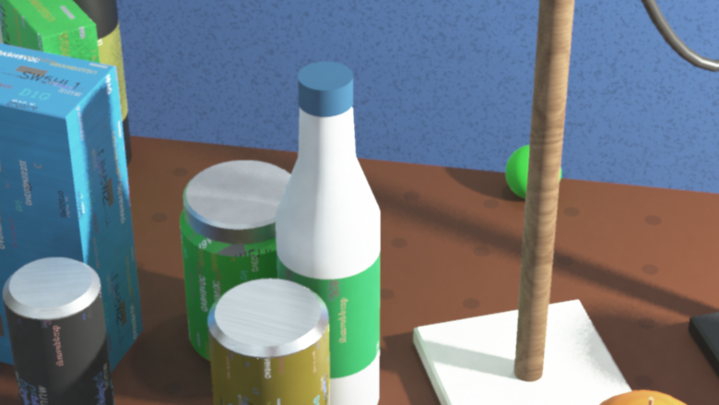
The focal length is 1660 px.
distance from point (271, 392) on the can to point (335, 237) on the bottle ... 9.4 centimetres.
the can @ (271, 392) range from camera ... 89.8 centimetres.
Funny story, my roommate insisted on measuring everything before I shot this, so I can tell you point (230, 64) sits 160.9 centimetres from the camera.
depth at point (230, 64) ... 160.9 centimetres.
